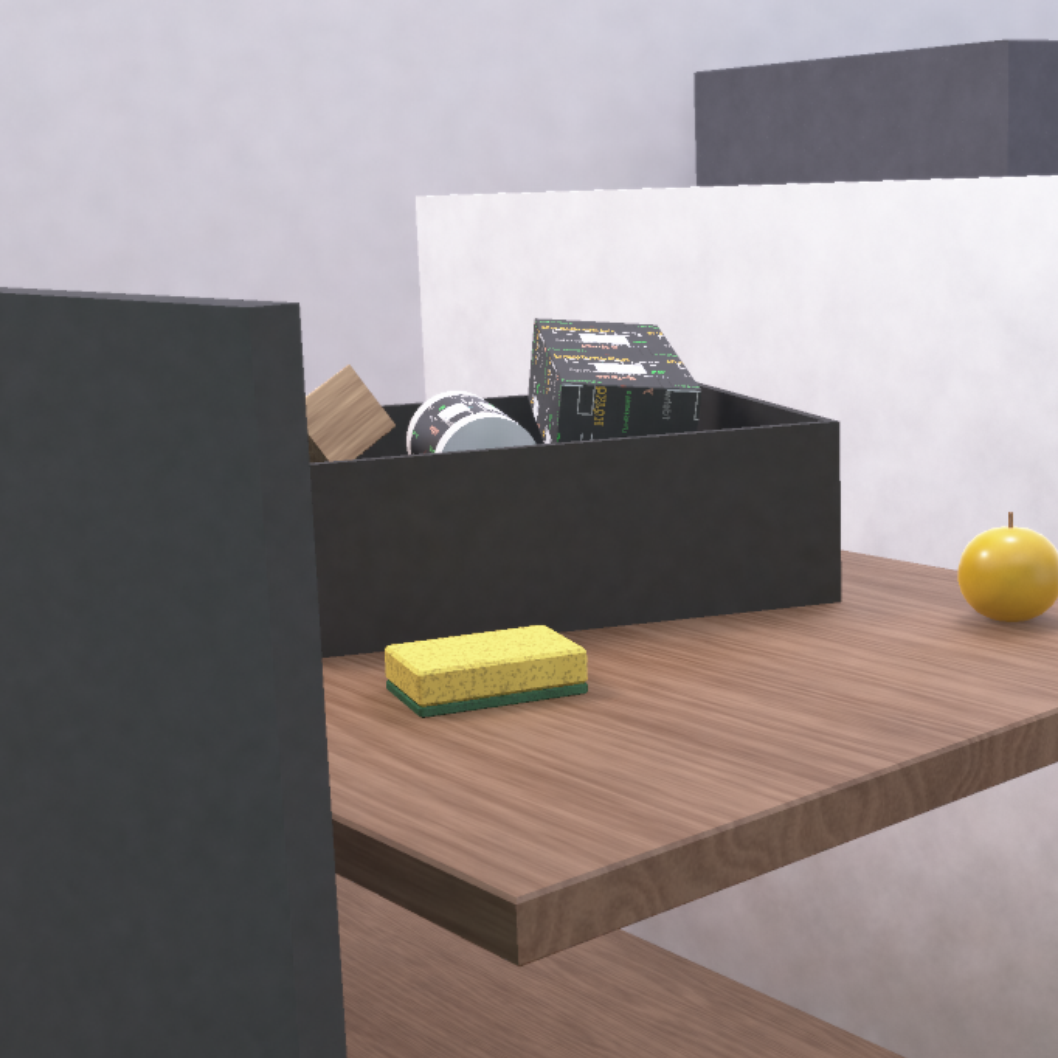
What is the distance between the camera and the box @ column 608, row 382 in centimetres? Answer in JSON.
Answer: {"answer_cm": 117}
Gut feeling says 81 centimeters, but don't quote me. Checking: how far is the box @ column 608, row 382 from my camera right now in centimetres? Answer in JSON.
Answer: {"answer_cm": 117}
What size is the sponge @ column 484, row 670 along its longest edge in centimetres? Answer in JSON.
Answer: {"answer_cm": 11}
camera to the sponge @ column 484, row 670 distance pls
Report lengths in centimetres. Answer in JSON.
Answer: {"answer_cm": 98}
